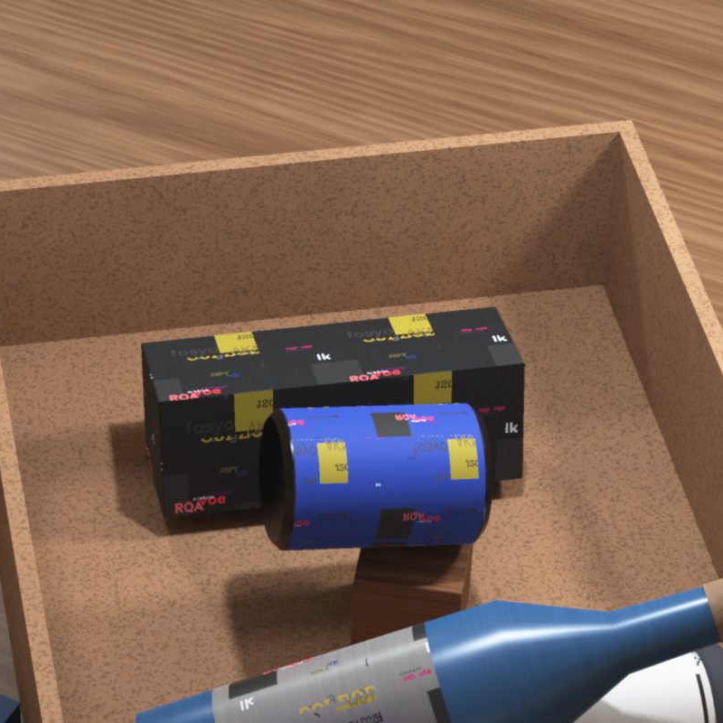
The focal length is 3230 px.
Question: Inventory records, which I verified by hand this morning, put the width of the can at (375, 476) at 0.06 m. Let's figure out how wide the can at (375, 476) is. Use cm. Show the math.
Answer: Actual size ≈ 6.0 cm (as stated)
No estimate is needed, so the answer is 6.0 cm.
